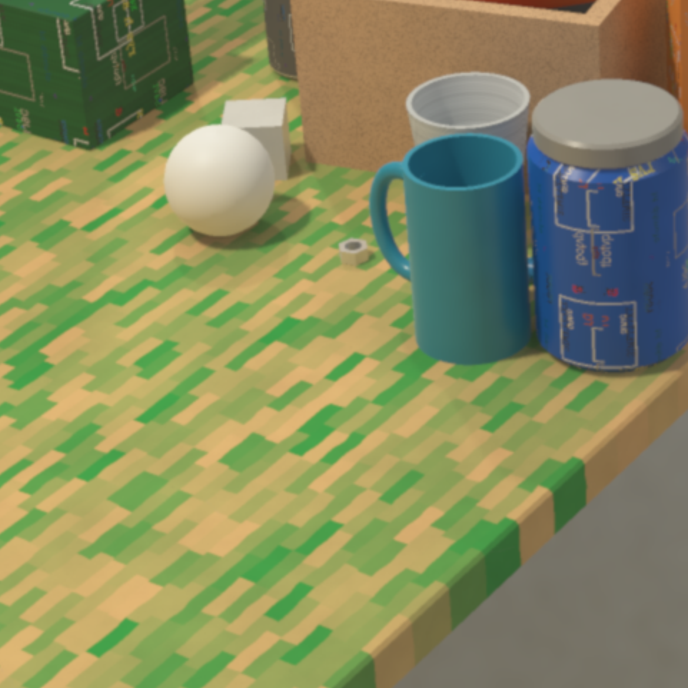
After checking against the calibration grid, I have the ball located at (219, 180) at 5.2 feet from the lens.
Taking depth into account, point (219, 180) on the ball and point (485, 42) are 0.6 feet apart.
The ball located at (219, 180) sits 5.2 feet from the camera.
